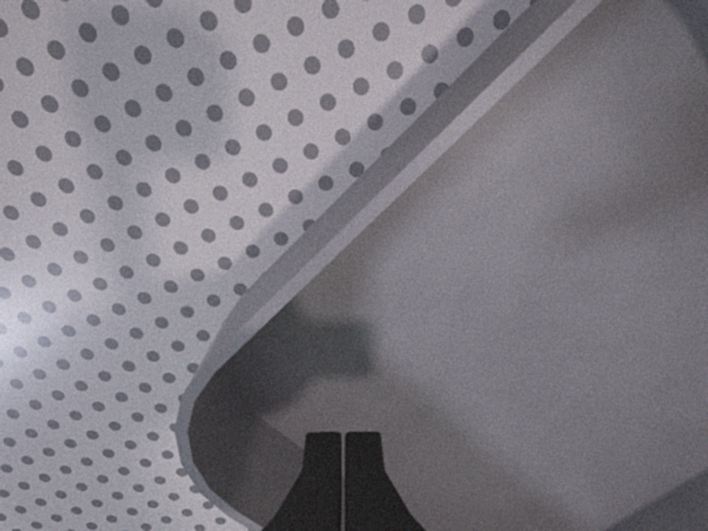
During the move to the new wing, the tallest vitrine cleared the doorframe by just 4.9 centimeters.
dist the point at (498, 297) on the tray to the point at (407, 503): 10.8 centimeters
